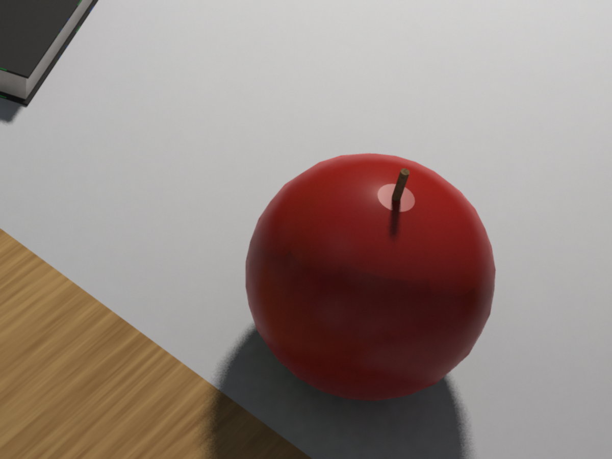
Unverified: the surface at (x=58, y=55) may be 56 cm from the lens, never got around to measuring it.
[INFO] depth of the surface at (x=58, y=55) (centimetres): 45.4
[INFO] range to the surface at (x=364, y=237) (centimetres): 33.3
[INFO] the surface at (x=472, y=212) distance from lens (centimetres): 35.6
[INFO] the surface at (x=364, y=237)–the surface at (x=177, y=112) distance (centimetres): 13.7
